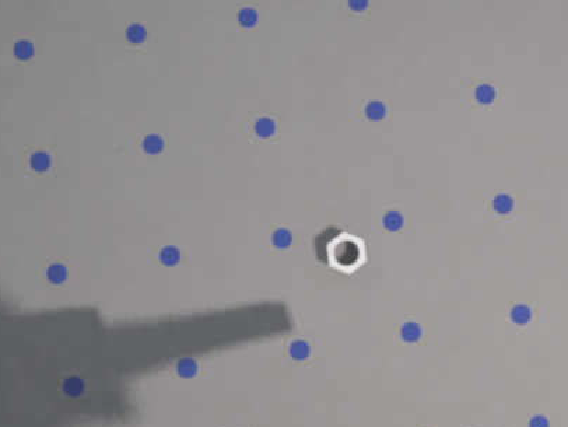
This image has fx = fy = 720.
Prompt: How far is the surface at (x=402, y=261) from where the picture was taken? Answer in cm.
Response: I'd say 19.2 cm.

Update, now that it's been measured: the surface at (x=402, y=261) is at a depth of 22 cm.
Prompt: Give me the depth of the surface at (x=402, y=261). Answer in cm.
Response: It's 22 cm away.

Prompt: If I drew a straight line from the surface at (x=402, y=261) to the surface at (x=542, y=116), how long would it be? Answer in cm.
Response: I get 6.3 cm.

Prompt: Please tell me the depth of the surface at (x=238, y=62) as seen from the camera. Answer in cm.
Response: It's 22.7 cm away.

